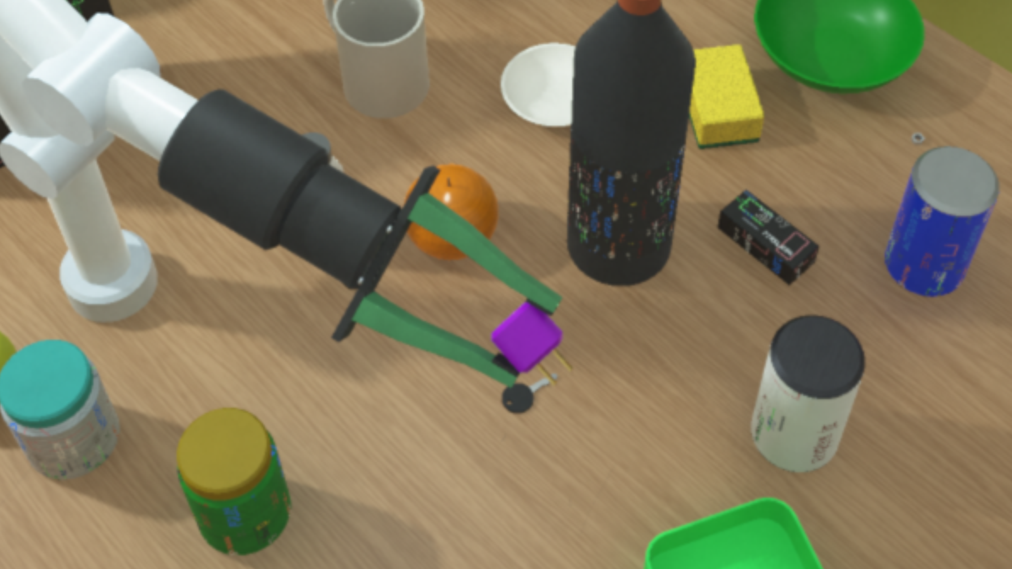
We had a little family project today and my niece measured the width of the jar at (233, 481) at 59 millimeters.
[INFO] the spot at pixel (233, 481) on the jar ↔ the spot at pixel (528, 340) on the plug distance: 244 millimeters
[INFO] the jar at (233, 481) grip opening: 59 millimeters
